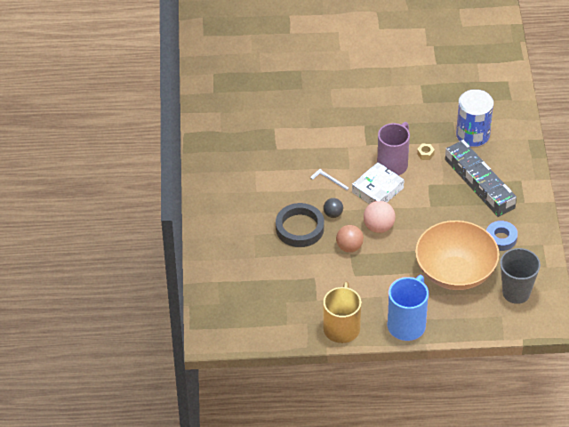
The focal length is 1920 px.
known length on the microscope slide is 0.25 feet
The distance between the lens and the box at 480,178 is 13.3 feet.
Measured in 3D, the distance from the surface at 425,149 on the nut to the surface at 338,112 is 0.7 feet.
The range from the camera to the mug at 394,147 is 13.3 feet.
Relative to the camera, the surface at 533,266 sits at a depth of 12.7 feet.
